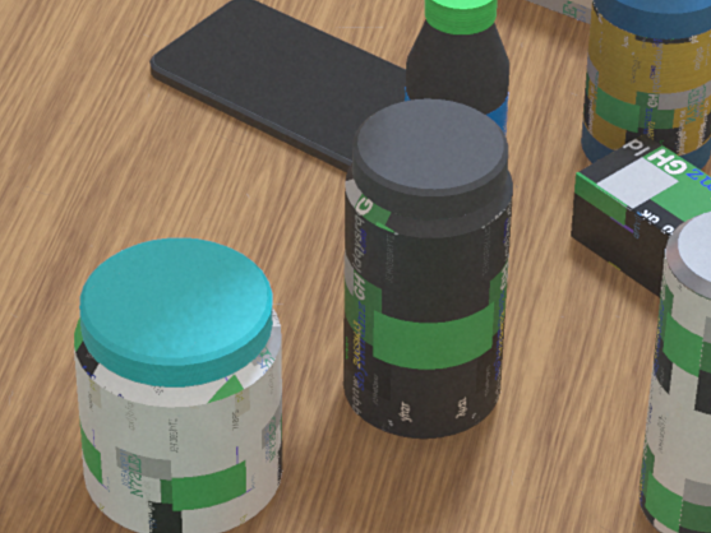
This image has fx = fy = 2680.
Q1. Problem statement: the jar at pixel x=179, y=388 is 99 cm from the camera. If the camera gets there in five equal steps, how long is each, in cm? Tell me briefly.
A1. That would be 19.8 cm.

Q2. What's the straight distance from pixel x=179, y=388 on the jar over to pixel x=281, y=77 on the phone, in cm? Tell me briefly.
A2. Going straight from pixel x=179, y=388 on the jar to pixel x=281, y=77 on the phone covers 30.1 cm.

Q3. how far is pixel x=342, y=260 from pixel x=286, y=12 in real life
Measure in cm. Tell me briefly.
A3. From pixel x=286, y=12 to pixel x=342, y=260 it is 18.9 cm.

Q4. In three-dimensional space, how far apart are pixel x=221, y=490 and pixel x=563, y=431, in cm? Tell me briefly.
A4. The direct distance between pixel x=221, y=490 and pixel x=563, y=431 works out to 15.3 cm.

